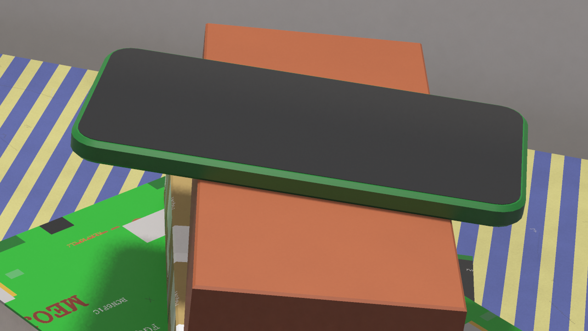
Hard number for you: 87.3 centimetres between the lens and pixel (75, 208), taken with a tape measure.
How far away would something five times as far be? 436.5 centimetres
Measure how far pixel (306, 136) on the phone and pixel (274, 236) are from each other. roughly 5.1 centimetres
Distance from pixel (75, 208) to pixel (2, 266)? roughly 18.5 centimetres
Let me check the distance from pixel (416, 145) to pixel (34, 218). roughly 28.5 centimetres
